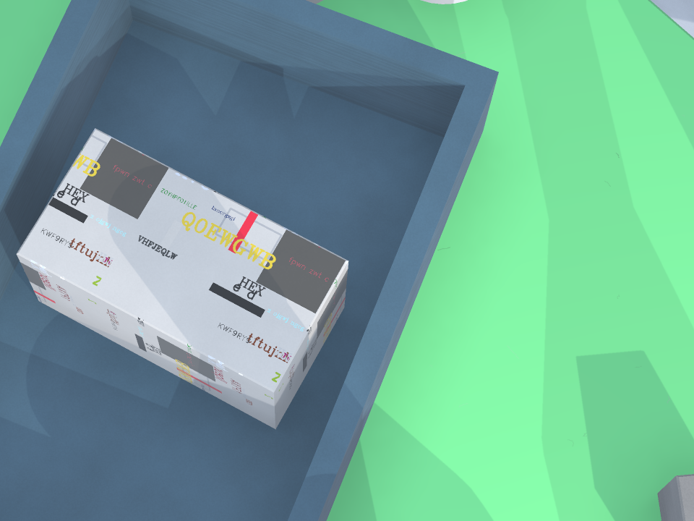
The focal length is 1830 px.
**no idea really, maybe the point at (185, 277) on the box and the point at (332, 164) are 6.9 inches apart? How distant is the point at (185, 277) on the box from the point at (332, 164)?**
The distance is about 5.2 inches.

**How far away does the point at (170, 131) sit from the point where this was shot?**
Approximately 36.3 inches.

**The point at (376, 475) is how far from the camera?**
The depth is 34.5 inches.

